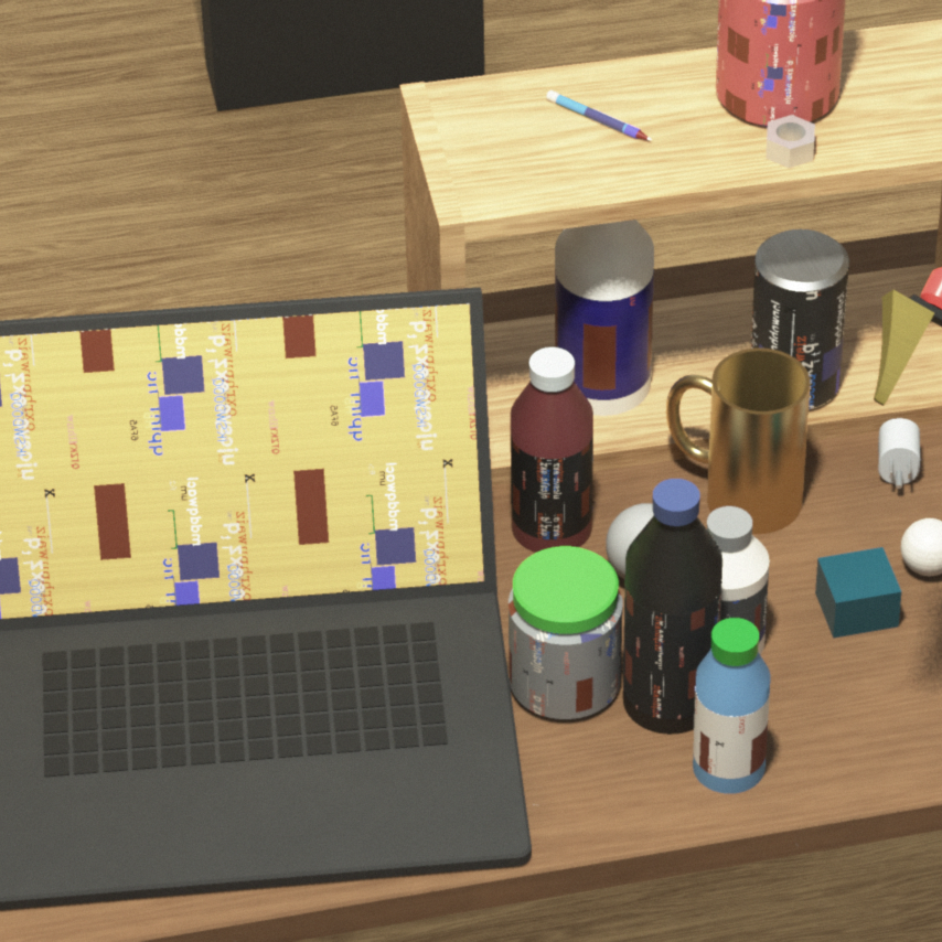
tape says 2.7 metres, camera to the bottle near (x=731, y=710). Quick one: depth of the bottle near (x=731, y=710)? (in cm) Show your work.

Depth = 270.0 cm, as given
So the depth is 270.0 cm.
